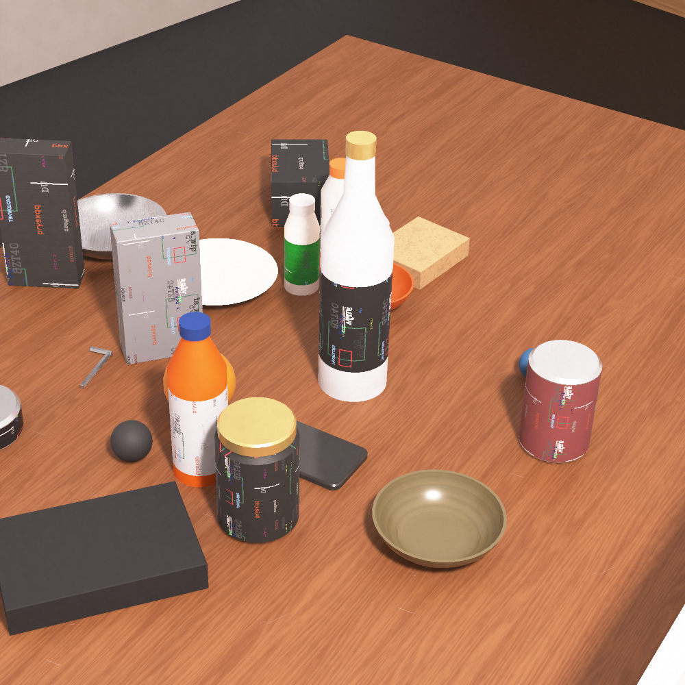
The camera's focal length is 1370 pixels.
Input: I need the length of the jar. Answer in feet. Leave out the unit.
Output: 0.5
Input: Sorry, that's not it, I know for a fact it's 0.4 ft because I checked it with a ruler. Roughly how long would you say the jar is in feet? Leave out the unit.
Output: 0.4
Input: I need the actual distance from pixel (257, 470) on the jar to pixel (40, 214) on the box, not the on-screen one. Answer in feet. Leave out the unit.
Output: 1.5
